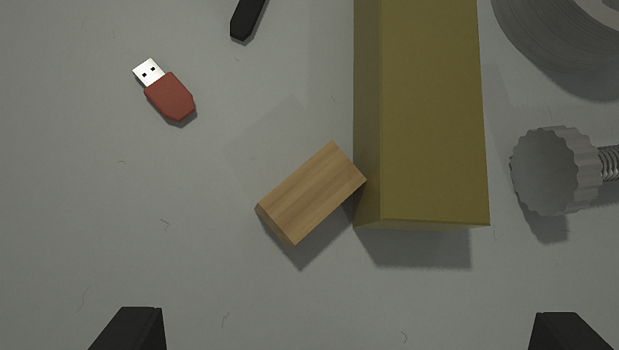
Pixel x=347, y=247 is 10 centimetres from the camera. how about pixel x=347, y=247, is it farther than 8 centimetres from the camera yes
